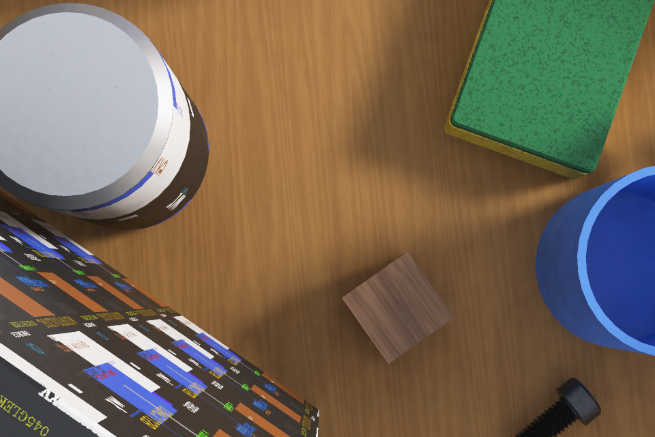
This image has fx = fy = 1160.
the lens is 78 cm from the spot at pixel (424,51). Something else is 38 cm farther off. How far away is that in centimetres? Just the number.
116

